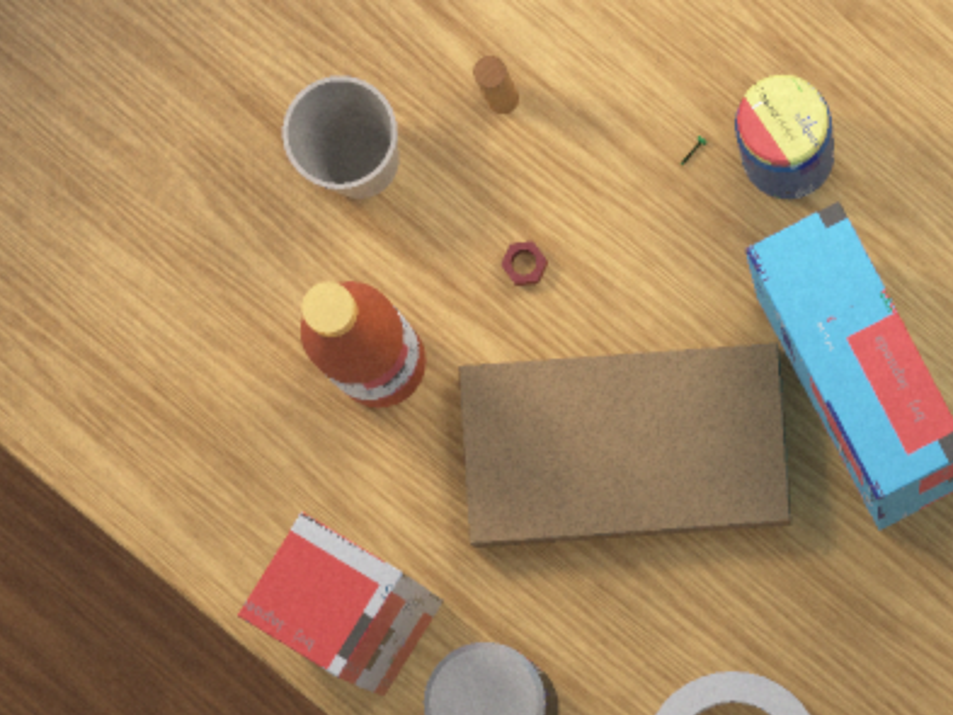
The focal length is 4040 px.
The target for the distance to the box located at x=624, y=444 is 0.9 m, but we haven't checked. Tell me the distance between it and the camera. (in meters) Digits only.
2.6
